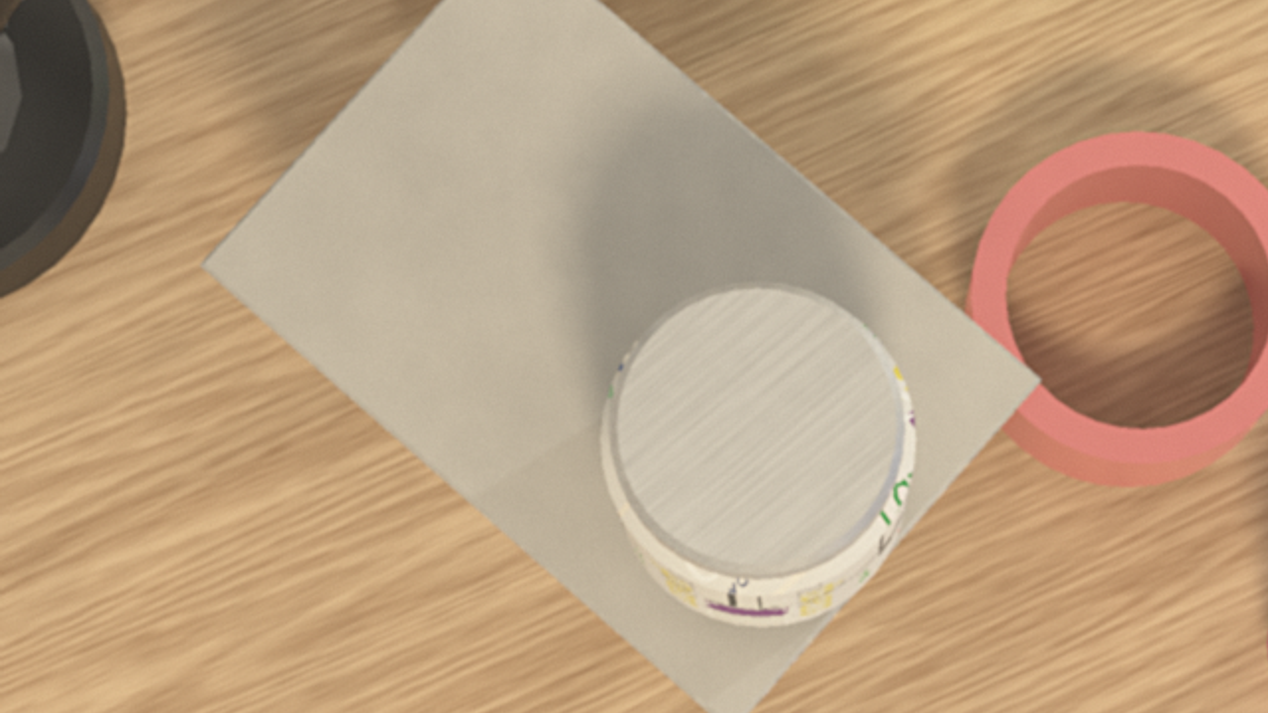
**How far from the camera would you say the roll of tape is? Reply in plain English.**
Roughly 101.9 cm from the viewpoint.

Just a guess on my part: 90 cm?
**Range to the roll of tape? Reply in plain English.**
Looks like 101.9 cm.

